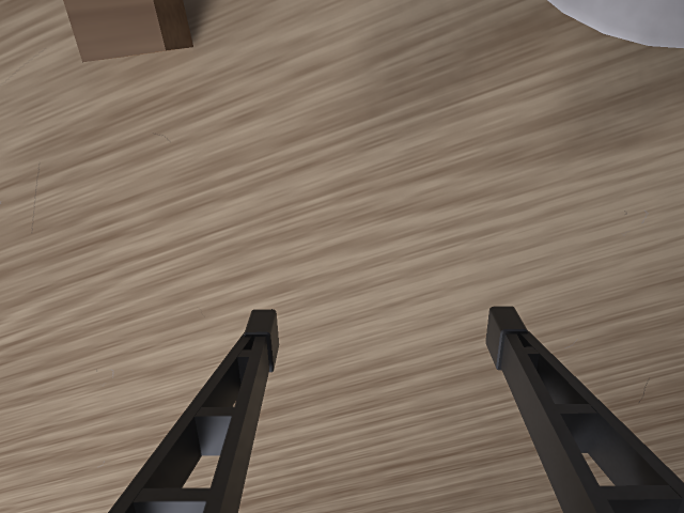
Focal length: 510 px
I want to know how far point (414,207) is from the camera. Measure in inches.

approx. 8.6 inches

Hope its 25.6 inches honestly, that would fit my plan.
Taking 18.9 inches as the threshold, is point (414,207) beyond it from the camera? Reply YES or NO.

NO

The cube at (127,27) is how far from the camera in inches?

approx. 6.6 inches

